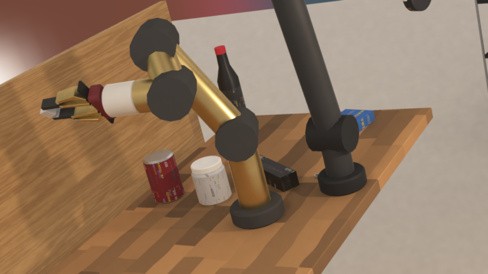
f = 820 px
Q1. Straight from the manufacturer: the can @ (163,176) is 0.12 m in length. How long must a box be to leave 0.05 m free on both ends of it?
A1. 0.22 m.

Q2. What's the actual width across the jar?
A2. 0.07 m.

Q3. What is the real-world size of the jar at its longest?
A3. 0.11 m.

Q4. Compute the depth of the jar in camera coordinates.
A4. 1.76 m.

